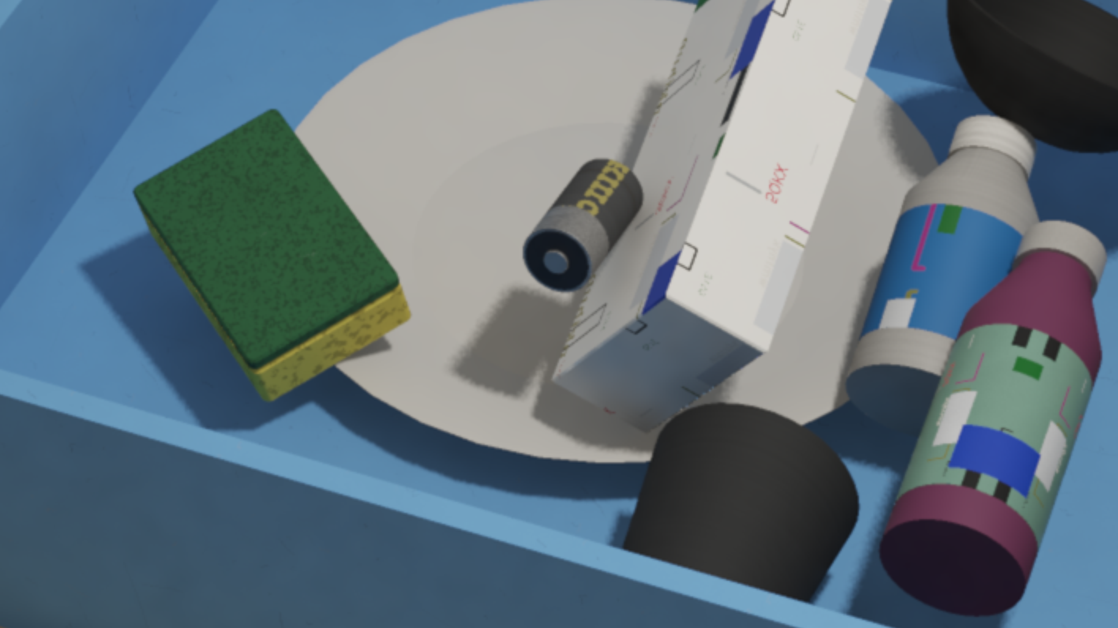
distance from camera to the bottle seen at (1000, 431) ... 112.1 centimeters
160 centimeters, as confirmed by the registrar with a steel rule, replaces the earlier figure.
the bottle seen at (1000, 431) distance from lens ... 160 centimeters
